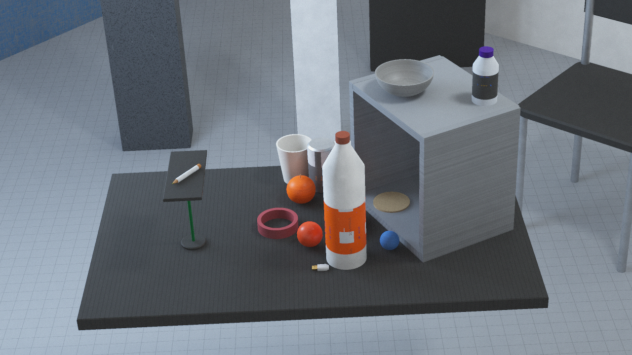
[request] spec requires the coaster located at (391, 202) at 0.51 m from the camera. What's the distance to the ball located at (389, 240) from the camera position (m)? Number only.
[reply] 2.52
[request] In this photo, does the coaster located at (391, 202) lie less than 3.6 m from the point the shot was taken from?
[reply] Yes.
